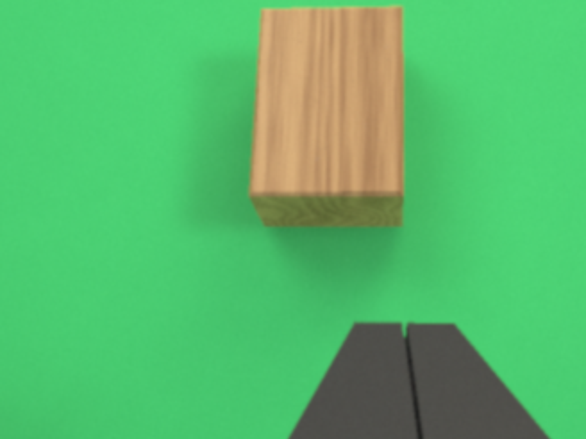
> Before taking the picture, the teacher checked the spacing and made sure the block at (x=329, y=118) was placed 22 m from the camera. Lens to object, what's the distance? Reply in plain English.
Roughly 22 centimeters. The 22 m figure must have the wrong number or unit.
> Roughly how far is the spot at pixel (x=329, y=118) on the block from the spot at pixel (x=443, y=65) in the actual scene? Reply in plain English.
Around 6 centimeters, point to point.
